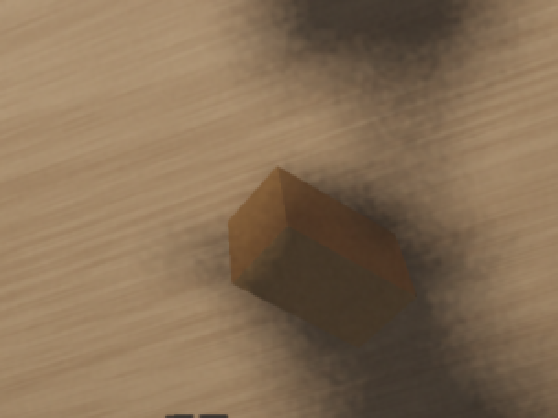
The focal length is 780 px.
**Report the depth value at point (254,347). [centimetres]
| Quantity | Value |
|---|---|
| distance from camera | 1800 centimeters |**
I think there's been a mix-up: it looks like 34.9 centimeters, not 1800 centimeters.

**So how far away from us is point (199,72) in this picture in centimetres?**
About 26.4 centimeters.

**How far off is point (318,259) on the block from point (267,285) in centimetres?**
That's roughly 2.1 centimeters.

